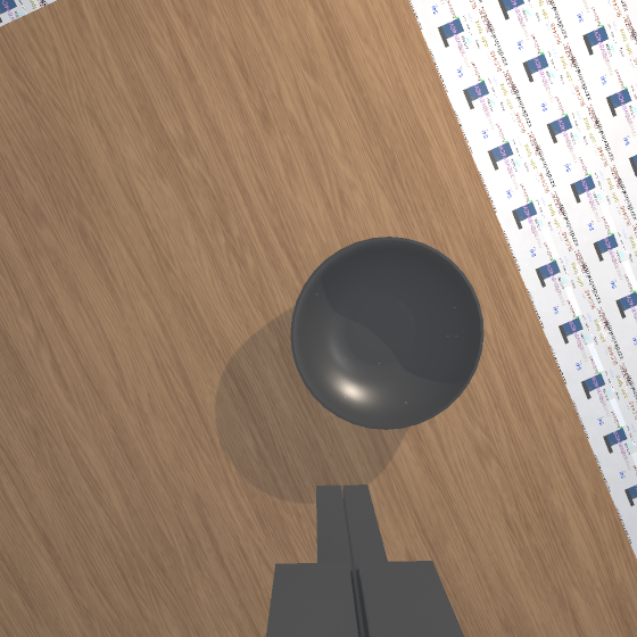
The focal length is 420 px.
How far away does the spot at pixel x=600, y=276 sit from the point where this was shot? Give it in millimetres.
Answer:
1332 millimeters
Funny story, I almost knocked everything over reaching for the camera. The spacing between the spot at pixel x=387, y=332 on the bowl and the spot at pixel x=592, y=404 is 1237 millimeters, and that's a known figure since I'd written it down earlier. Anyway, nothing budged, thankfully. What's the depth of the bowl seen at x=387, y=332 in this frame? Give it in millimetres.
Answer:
473 millimeters
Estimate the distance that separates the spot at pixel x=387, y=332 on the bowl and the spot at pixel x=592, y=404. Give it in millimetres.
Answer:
1237 millimeters
